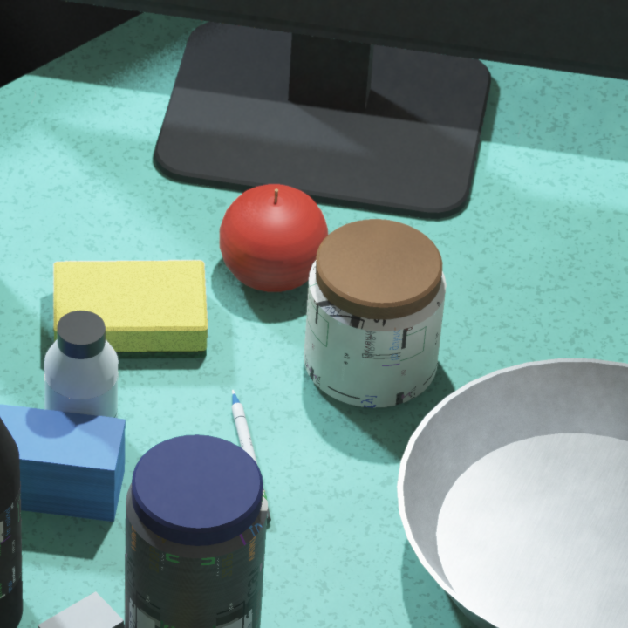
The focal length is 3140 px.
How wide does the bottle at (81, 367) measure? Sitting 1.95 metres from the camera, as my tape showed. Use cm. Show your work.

Distance ~ 195.0 cm (your figure)
Opposite edges: (44, 363), (117, 363)
Size in the image = 117 - 44 = 73 px
True size = distance * size in the image / focal length = 195.0 * 73 / 3140 = 4.5 cm
